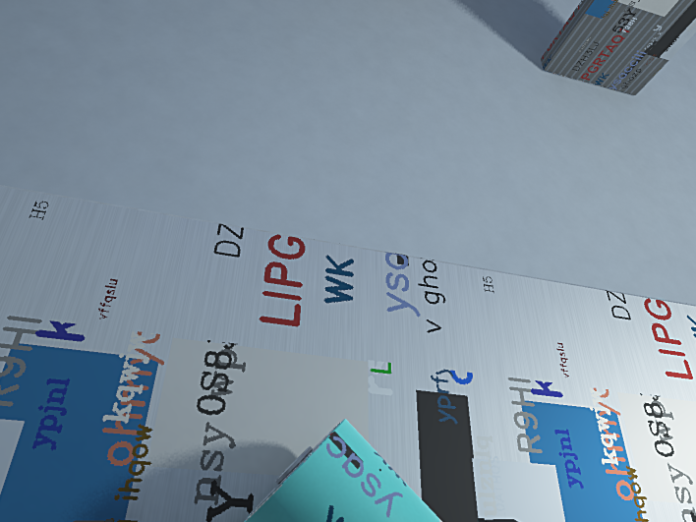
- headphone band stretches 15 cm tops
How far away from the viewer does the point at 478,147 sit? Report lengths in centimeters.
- 131.1 cm.
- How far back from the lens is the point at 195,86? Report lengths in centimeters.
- 115.2 cm.
